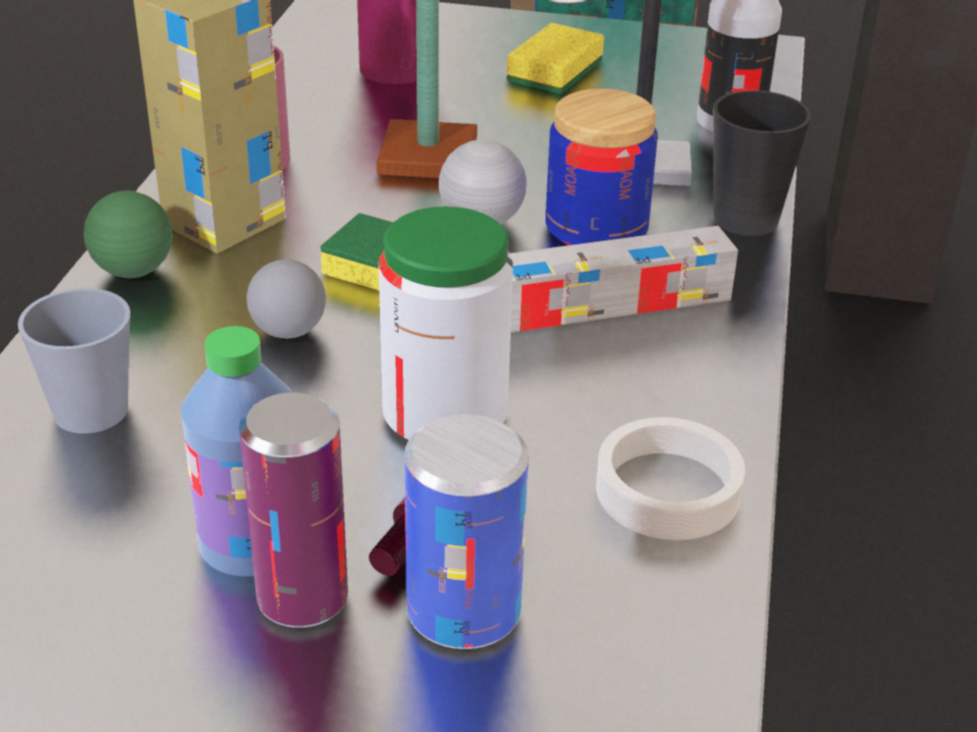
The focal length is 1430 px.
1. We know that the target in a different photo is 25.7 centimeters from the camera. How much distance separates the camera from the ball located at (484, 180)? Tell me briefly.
Estimated at 113.5 centimeters.
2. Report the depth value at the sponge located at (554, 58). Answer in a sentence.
Its depth is about 139.4 centimeters.
